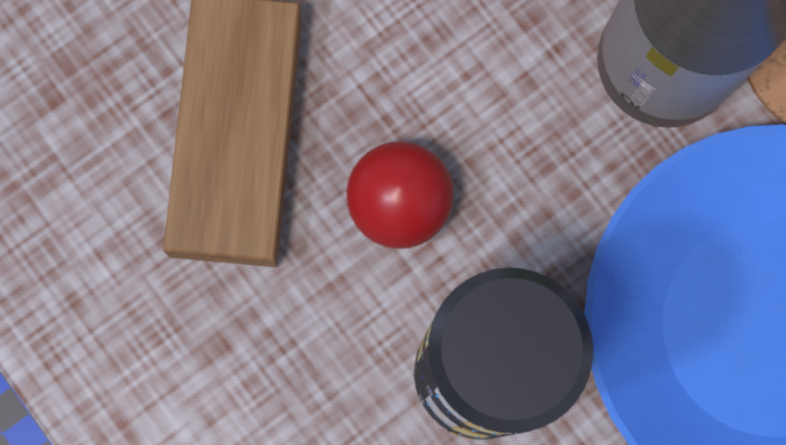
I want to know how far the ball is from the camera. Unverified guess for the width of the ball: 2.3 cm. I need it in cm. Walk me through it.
Actual size ≈ 4.1 cm
Opposite edges: (348, 186), (452, 203)
Apparent size = sqrt((452 - 348)^2 + (203 - 186)^2) = 105 px
Focal length ≈ 1510 px
Depth = focal length * actual size / apparent size = 1510 * 4.1 / 105 = 59.0 cm
